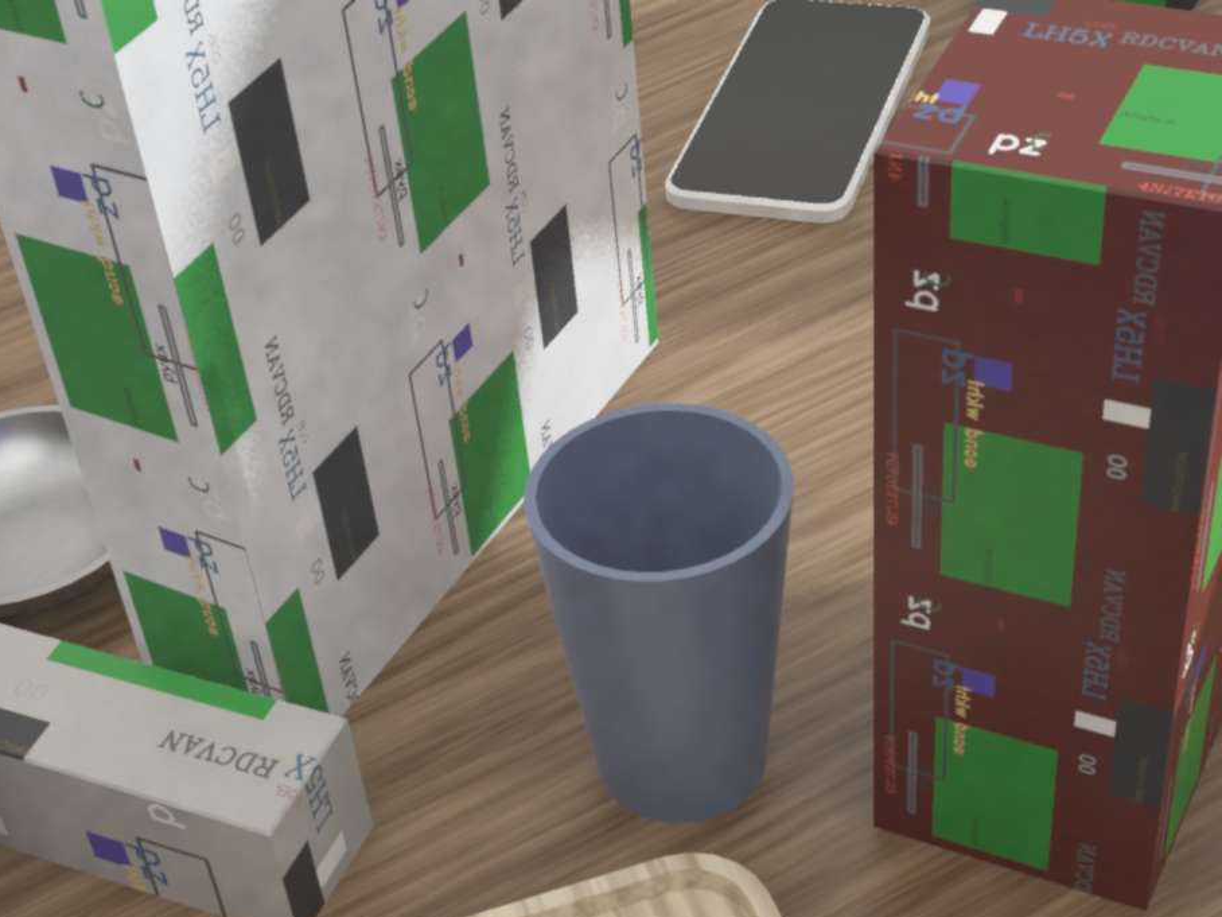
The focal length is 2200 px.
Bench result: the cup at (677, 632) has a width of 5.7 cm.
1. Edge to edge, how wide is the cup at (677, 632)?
5.7 cm.
